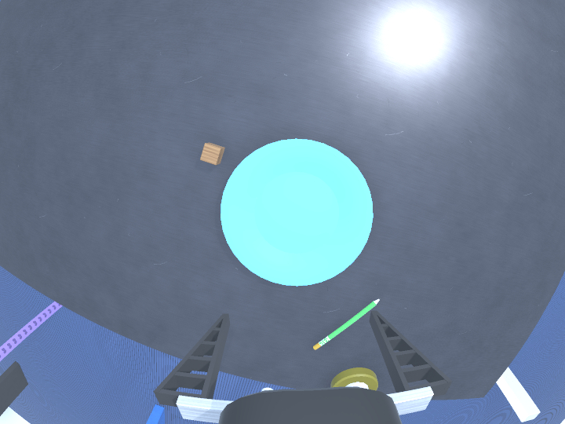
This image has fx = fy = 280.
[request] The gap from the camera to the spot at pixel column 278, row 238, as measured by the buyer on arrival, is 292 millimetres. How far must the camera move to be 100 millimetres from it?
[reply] That would be 192 millimetres.
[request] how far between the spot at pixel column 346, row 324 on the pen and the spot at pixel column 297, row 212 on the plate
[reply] 151 millimetres
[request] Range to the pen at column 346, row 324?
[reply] 315 millimetres.
